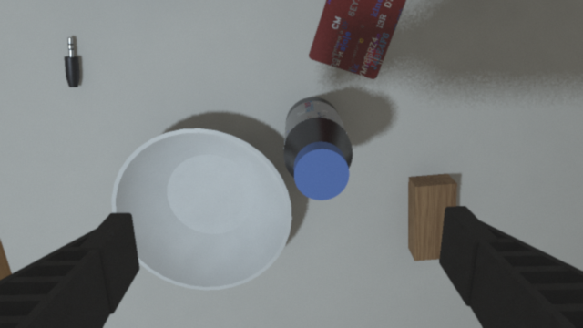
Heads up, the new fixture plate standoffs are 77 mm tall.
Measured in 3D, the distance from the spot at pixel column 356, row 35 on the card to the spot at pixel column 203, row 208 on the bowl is 183 mm.
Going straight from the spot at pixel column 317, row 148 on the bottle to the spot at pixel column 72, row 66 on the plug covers 202 mm.
